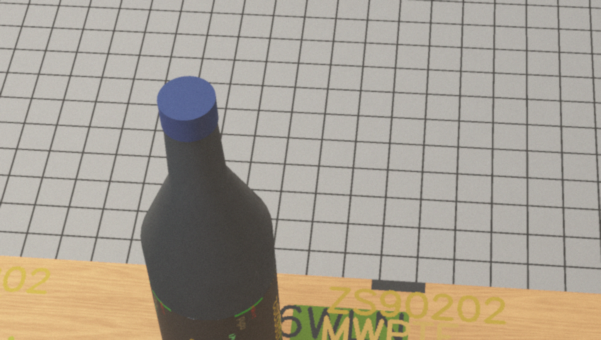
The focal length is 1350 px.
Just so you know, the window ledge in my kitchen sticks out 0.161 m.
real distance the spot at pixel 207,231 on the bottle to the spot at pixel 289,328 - 0.232 m
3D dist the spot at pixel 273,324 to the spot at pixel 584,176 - 1.19 m
